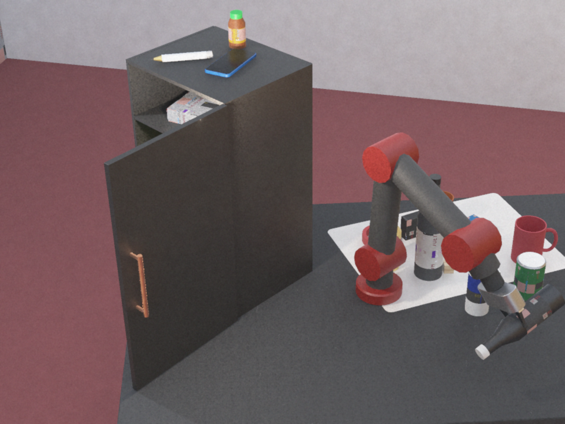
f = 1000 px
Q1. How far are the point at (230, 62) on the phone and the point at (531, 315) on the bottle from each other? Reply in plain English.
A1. A straight line from the point at (230, 62) on the phone to the point at (531, 315) on the bottle would be 0.91 meters long.

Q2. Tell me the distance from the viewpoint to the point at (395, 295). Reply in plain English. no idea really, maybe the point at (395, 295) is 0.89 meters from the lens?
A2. The camera sees the point at (395, 295) at a depth of 2.58 meters.

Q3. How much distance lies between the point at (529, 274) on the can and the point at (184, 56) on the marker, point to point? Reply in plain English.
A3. The vector from the point at (529, 274) on the can to the point at (184, 56) on the marker has a length of 1.02 meters.

